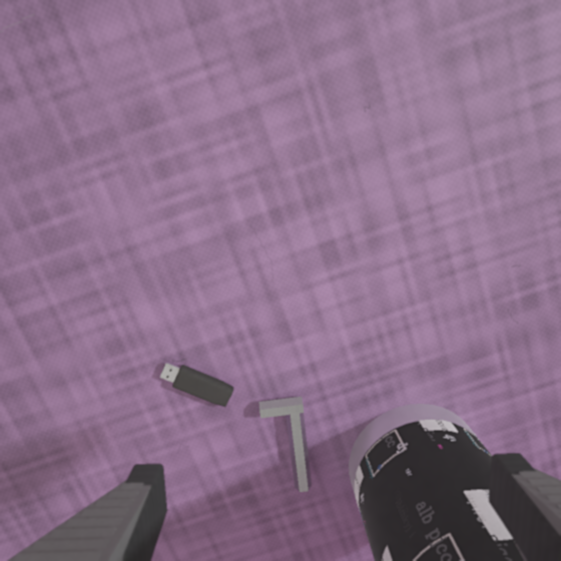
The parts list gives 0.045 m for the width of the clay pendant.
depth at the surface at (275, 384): 0.231 m
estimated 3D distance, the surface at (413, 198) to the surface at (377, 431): 0.112 m
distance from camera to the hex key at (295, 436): 0.23 m
